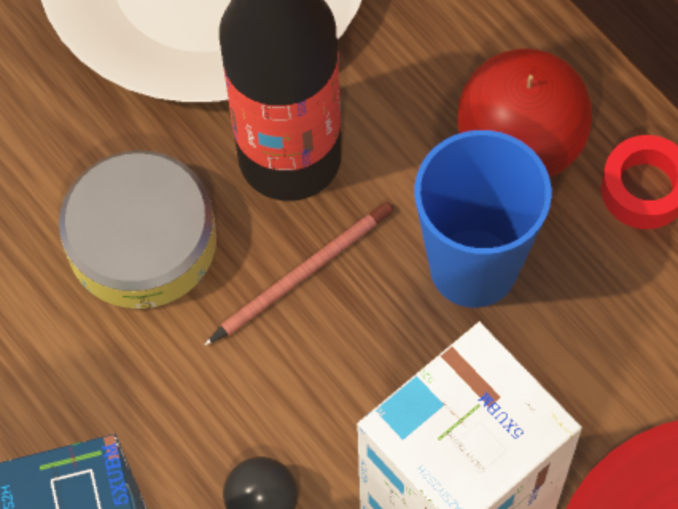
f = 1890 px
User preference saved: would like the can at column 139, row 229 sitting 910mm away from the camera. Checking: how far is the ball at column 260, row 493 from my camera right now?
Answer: 971mm.
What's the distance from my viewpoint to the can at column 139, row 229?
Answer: 1037mm.
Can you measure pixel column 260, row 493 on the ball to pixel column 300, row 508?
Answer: 44mm.
